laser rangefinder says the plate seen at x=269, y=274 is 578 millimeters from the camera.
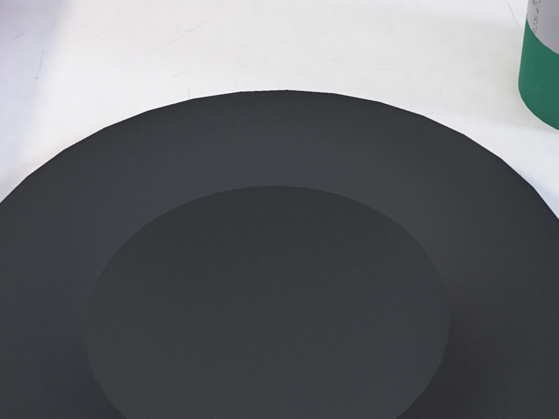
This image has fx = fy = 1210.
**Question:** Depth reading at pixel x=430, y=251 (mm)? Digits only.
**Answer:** 584

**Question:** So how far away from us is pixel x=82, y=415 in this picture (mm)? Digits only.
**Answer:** 518

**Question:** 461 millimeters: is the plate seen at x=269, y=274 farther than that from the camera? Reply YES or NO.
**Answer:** YES

